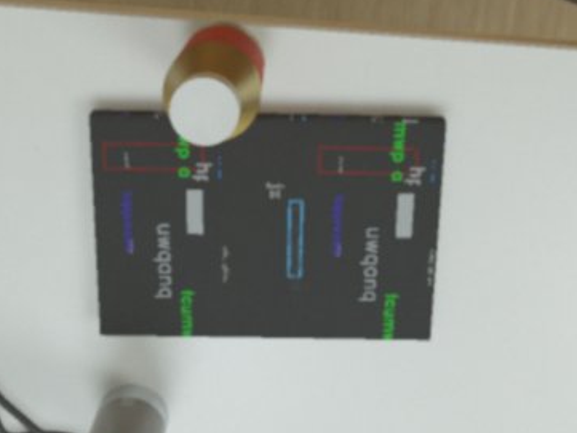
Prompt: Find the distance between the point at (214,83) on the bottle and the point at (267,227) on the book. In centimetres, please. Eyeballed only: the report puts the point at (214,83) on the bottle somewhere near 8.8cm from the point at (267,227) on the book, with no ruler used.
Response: 15.1

